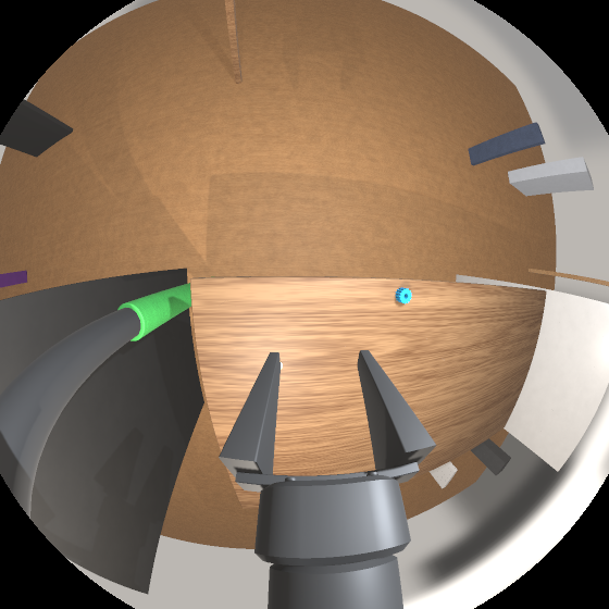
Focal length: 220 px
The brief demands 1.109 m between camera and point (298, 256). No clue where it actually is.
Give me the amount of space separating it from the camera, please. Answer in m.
approximately 1.211 m
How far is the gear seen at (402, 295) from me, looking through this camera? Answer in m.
approximately 0.458 m
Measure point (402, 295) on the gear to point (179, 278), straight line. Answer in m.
approximately 1.06 m
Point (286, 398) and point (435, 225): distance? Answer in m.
approximately 1.518 m
